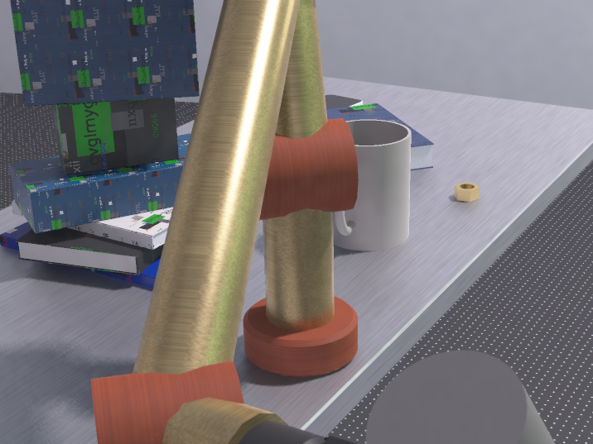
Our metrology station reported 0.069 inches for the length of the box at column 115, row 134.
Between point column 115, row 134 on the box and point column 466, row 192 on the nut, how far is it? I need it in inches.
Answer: 16.2 inches
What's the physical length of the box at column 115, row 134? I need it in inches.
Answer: I think there's been a mix-up: it looks like 4.8 inches, not 0.069 inches.
